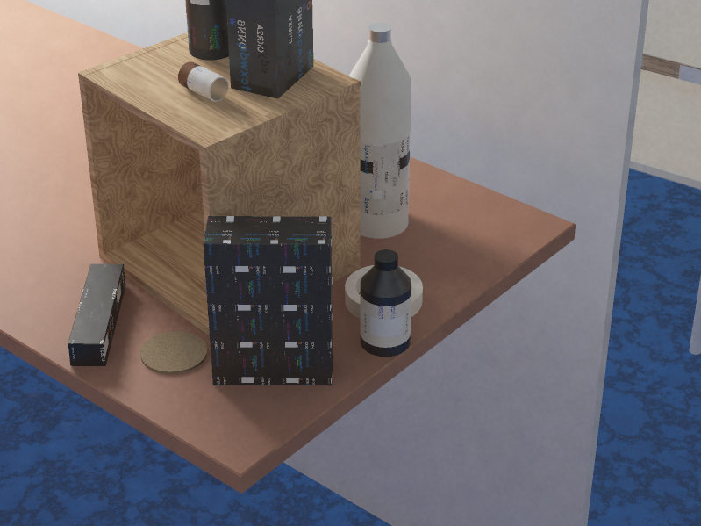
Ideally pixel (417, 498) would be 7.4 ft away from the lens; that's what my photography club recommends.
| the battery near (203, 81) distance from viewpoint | 6.1 ft |
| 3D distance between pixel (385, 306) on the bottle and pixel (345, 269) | 0.7 ft |
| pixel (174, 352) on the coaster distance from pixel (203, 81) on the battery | 1.1 ft |
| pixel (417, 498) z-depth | 9.5 ft |
